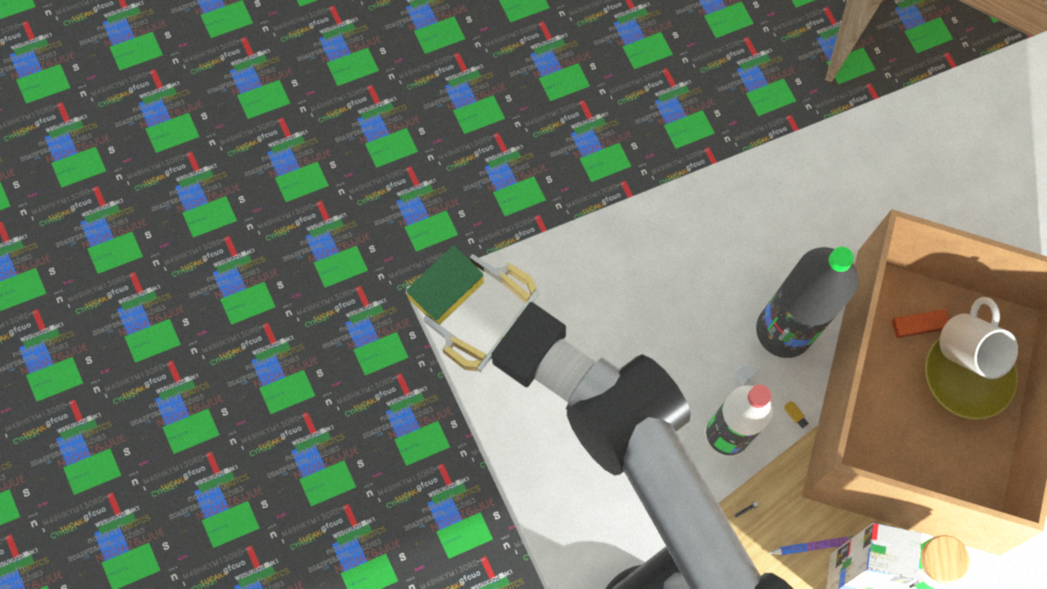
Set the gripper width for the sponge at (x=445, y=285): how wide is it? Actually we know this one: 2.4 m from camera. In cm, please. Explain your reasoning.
Distance = 240.0 cm (given)
Edge pixels: (429, 268), (462, 303)
Size in pixels = √((462 - 429)² + (303 - 268)²) = 48 px
Focal length ≈ 1840 px
Physical size = distance × size in pixels / focal length = 240.0 × 48 / 1840 = 6.3 cm
